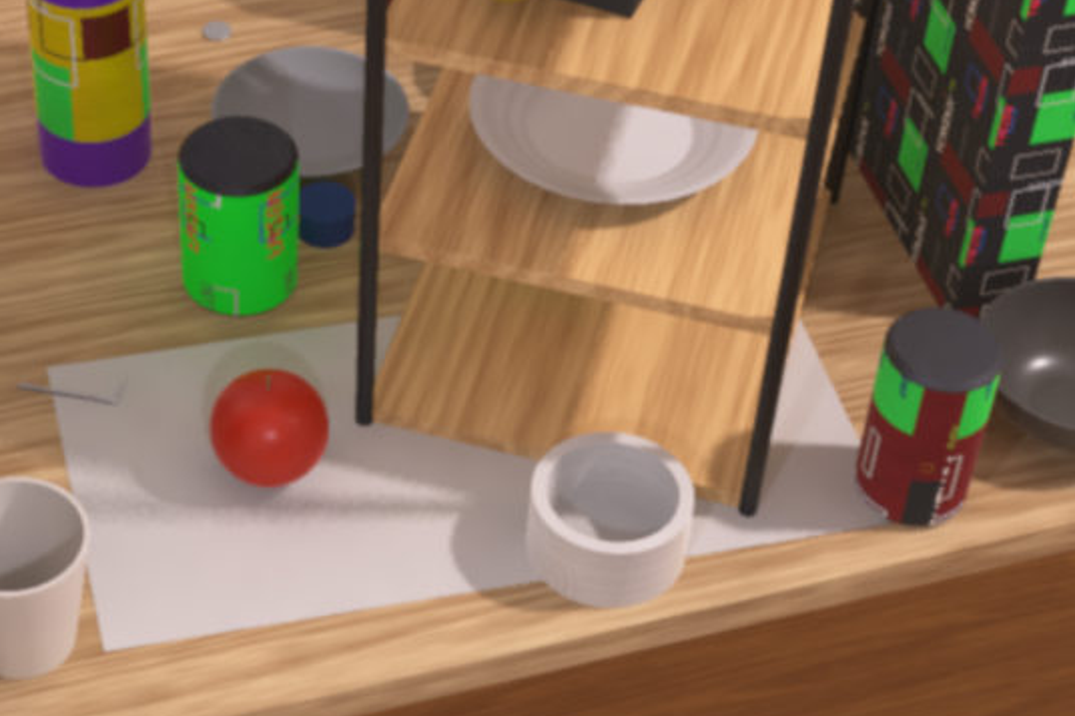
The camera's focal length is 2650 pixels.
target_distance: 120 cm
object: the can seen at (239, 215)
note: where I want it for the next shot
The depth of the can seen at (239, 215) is 161 cm.
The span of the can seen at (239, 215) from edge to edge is 7 cm.
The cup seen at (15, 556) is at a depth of 149 cm.
